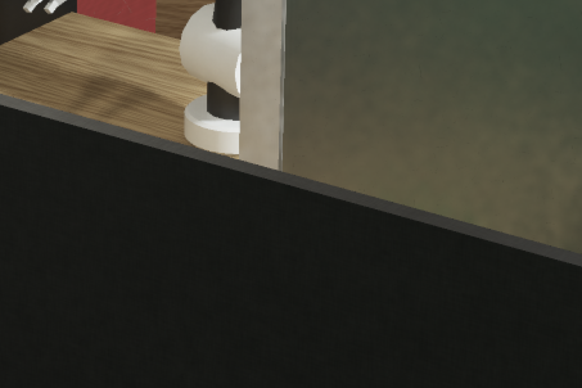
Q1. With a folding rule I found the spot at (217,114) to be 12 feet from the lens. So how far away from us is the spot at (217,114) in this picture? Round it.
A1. 12 feet

